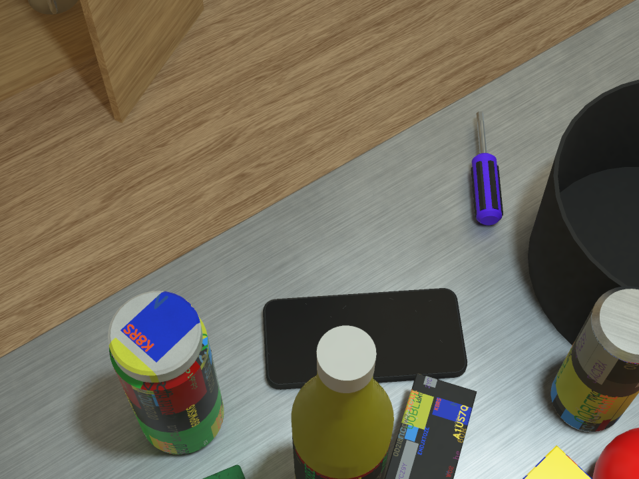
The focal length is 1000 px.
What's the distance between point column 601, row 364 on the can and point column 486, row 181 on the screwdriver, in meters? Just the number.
0.22
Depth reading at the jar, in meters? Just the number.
0.586
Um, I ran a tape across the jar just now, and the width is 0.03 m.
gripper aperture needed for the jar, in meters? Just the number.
0.03
